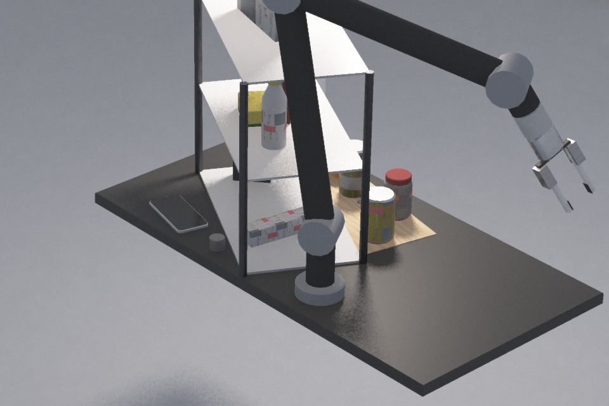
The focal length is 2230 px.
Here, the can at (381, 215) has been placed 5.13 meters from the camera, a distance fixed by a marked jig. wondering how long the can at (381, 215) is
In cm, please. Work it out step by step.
Depth ≈ 513.0 cm (given)
Edge pixels: (380, 244), (382, 187)
Size in pixels = √((382 − 380)² + (244 − 187)²) = 57 px
Actual size = depth × size in pixels ÷ focal length = 513.0 × 57 ÷ 2230 = 13.1 cm
